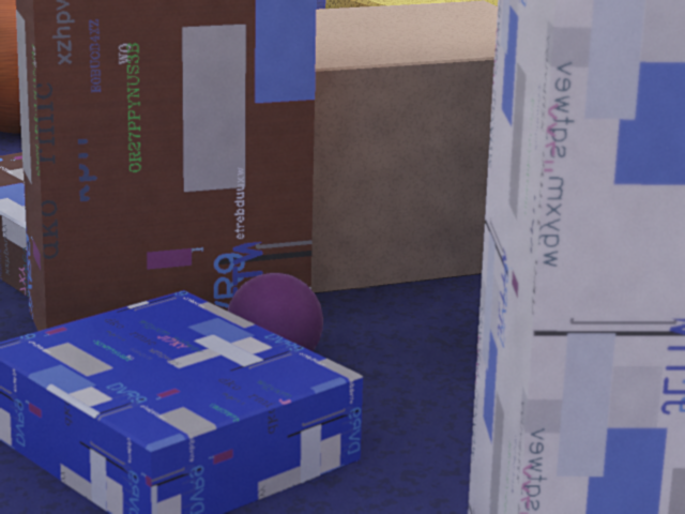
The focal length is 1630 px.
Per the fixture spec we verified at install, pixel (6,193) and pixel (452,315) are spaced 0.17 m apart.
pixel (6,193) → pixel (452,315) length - 0.17 m
